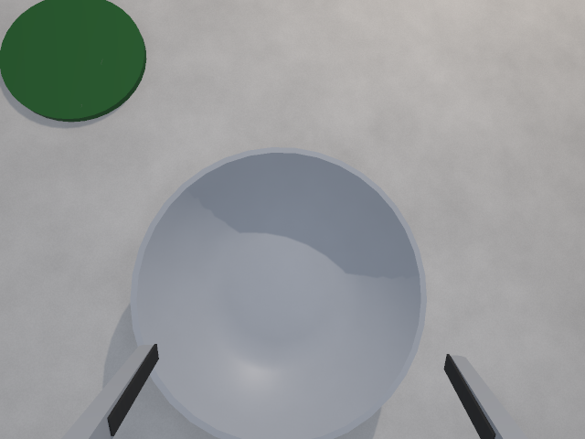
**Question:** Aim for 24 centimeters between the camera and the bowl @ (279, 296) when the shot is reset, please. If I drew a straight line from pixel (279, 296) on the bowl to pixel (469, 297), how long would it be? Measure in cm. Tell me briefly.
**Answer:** Straight line: 11.7 centimeters.

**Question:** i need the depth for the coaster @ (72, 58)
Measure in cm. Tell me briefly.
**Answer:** Looks like 21.3 centimeters.

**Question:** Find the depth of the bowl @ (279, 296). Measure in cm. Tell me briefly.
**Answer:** Approximately 19.7 centimeters.

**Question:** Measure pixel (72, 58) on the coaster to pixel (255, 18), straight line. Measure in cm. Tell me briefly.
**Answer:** 12 centimeters

